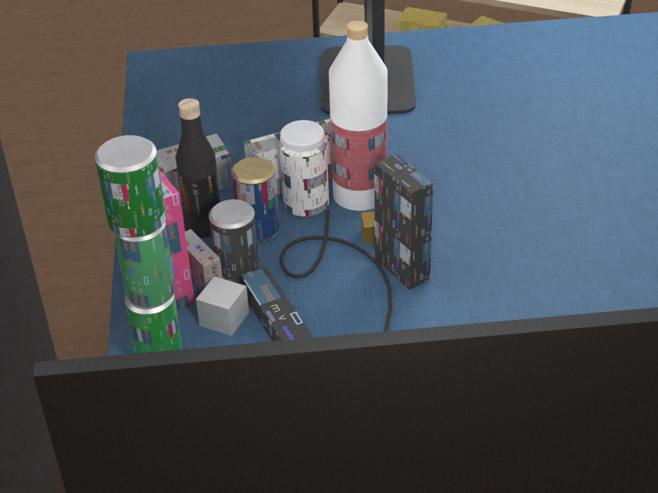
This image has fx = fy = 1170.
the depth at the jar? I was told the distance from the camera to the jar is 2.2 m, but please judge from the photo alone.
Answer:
about 1.8 m
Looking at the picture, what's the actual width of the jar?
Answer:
about 0.07 m
